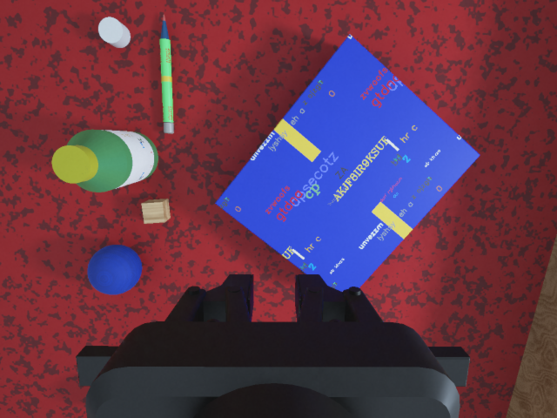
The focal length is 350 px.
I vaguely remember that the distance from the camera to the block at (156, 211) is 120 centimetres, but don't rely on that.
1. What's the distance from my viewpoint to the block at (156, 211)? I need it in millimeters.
Looks like 394 mm.
